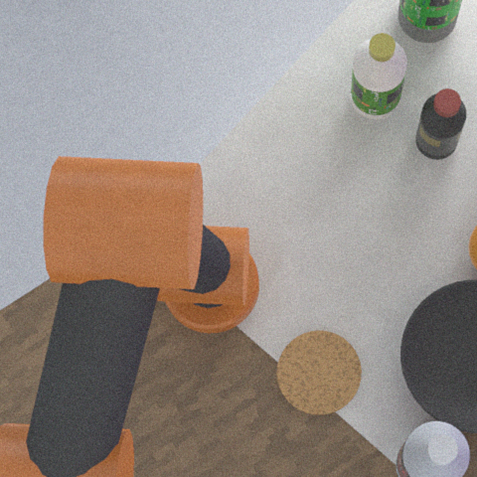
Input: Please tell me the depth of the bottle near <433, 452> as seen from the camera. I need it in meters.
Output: 1.2
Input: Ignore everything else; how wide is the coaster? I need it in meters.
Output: 0.1
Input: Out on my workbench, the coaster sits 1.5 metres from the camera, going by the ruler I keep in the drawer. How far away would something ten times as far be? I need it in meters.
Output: 15
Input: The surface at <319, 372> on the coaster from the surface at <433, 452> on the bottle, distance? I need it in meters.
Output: 0.3
